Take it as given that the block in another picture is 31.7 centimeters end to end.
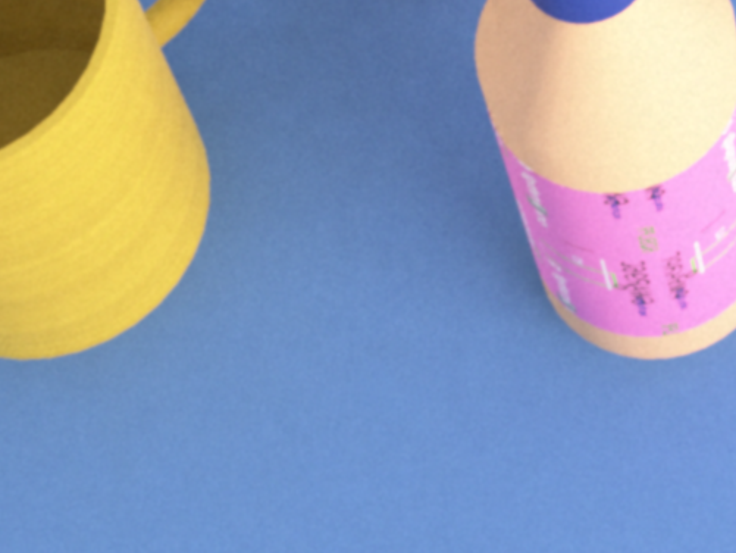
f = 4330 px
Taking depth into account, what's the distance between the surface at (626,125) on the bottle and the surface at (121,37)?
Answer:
About 13.3 centimeters.
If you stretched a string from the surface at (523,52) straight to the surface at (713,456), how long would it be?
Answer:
About 15.3 centimeters.
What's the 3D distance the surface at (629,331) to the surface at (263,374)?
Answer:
About 9.9 centimeters.
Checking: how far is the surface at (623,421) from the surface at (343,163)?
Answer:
About 10.6 centimeters.
